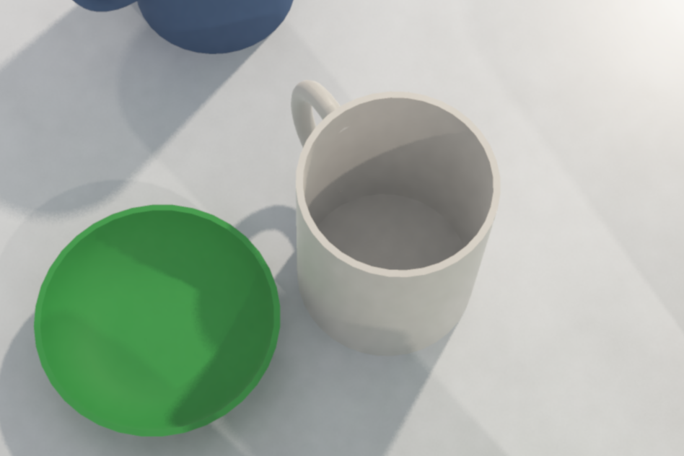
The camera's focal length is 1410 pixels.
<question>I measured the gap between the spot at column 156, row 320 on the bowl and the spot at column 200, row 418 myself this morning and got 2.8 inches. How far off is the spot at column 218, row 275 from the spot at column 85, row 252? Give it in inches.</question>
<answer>3</answer>
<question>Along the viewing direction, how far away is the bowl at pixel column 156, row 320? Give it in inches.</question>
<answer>31.4</answer>
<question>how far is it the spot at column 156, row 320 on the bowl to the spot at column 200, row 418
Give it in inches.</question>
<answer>2.8</answer>
